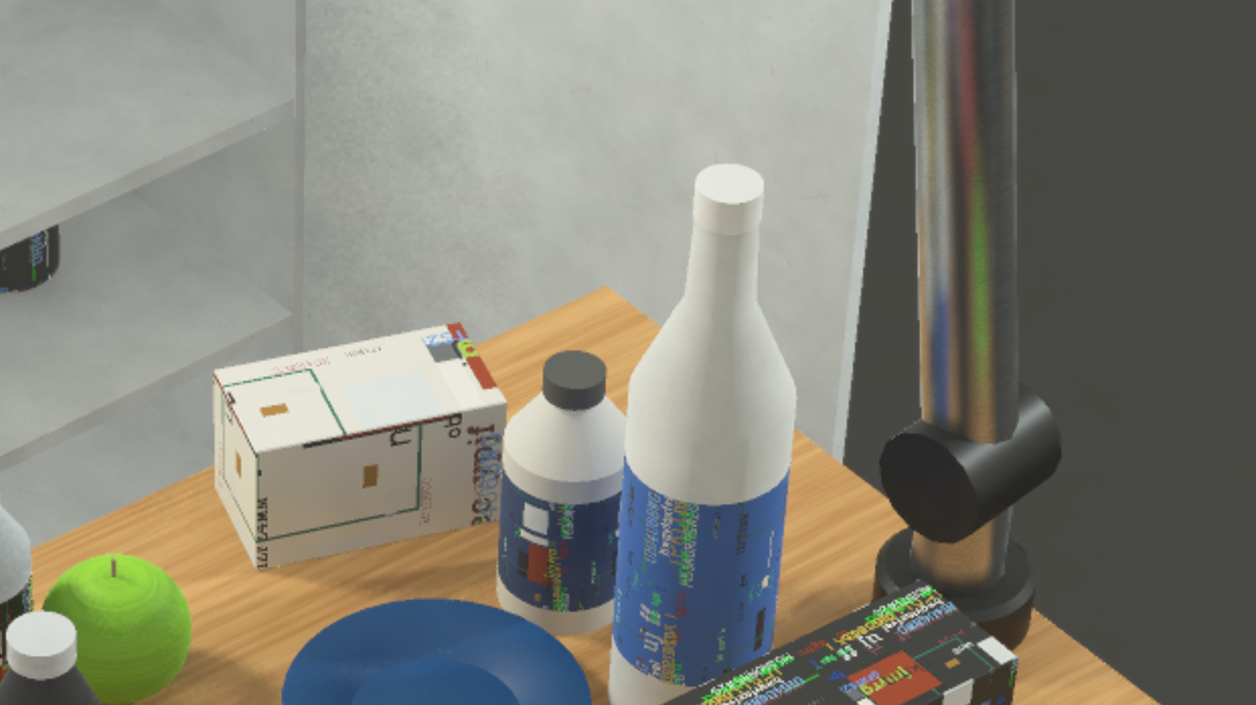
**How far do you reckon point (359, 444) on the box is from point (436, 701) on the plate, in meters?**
approximately 0.14 metres

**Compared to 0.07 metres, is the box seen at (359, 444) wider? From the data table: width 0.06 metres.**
nope

